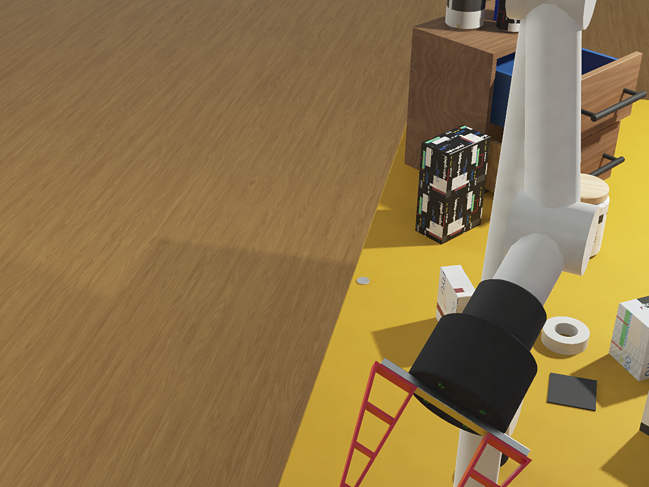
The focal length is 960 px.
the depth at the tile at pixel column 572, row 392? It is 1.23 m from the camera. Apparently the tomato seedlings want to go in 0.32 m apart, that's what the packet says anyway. 1.23 m
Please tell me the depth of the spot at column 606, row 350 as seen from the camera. around 1.31 m
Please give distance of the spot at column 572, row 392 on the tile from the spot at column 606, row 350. around 0.11 m
